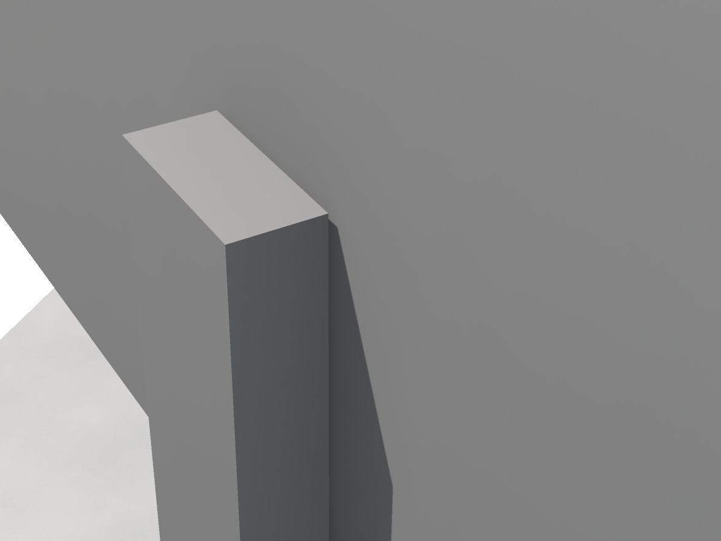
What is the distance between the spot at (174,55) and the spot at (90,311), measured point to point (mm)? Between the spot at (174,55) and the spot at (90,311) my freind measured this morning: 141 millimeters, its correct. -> 141 millimeters.
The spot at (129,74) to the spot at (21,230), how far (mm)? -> ~156 millimeters.
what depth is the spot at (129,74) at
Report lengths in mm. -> ~343 millimeters.
